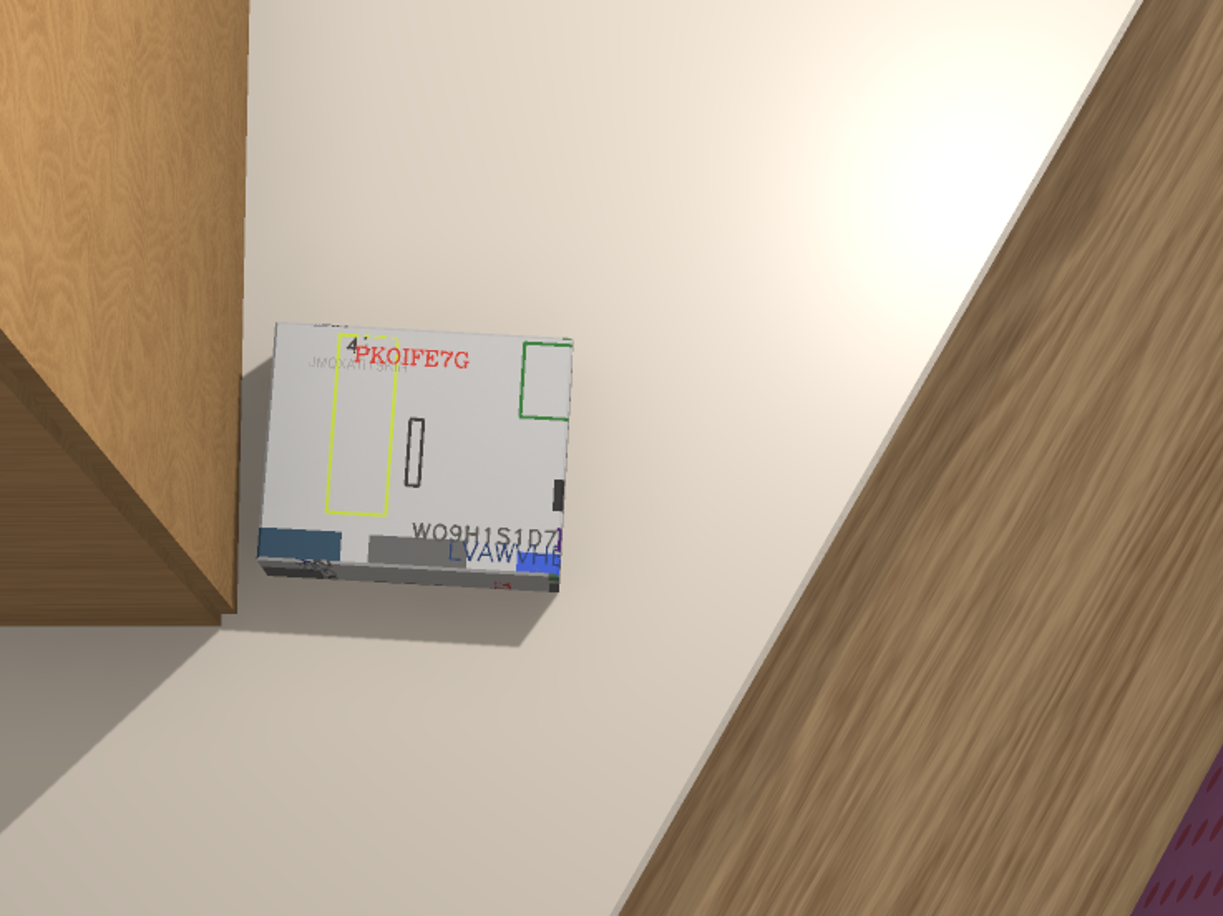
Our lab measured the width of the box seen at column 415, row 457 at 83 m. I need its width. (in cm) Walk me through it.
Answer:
83 m can't be right, so I'll go by the picture.
Distance: about 68.9 cm
Edges: (266, 448), (564, 465)
Span in the image = sqrt((564 - 266)^2 + (465 - 448)^2) = 298 px
Focal length: about 2490 px
Actual span = distance * span in the image / focal length = 68.9 * 298 / 2490 = 8.2 cm
